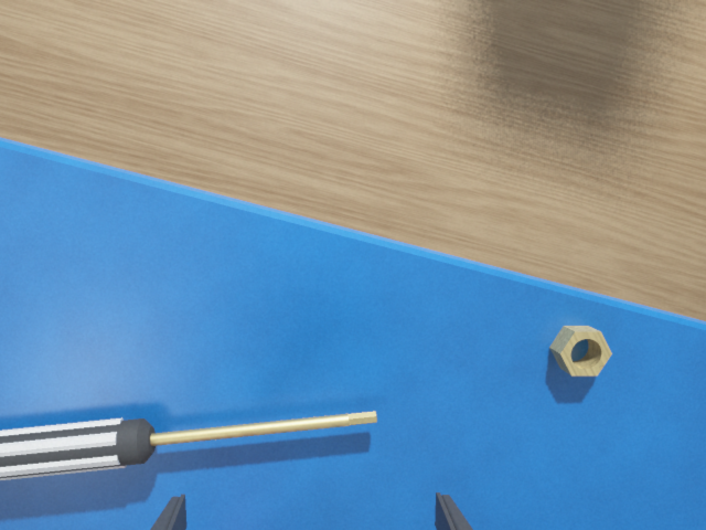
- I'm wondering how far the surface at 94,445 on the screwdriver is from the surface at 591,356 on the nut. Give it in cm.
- Approx. 17.8 centimetres.
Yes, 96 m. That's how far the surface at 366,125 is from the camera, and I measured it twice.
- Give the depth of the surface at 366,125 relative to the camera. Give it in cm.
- About 96.5 centimetres, going by the photo. Is 96 m a typo?
